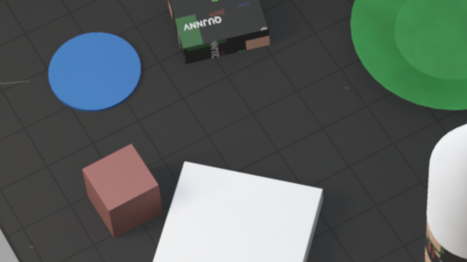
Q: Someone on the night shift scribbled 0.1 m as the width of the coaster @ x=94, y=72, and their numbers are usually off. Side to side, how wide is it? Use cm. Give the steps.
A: Depth ≈ 205.5 cm
Edge pixels: (49, 79), (140, 64)
Size in the image = sqrt((140 - 49)^2 + (79 - 64)^2) = 92 px
Focal length ≈ 2090 px
Real size = depth * size in the image / focal length = 205.5 * 92 / 2090 = 9.0 cm
